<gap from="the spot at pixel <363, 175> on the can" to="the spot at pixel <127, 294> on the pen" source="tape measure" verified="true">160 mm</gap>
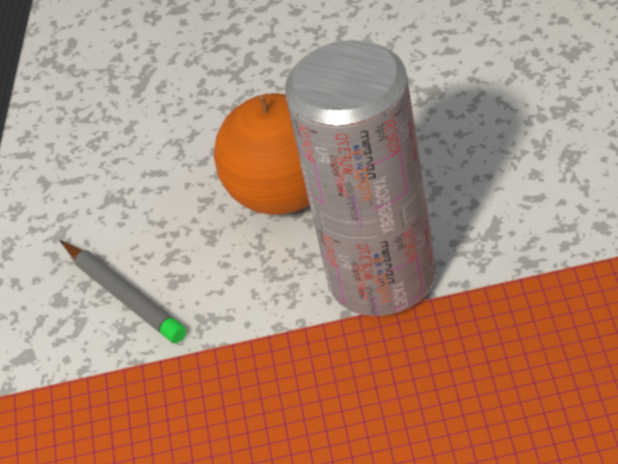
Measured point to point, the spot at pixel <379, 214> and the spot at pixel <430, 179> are 121 mm apart.
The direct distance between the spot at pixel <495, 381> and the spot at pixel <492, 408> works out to 16 mm.
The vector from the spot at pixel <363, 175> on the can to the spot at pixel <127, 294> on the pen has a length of 160 mm.
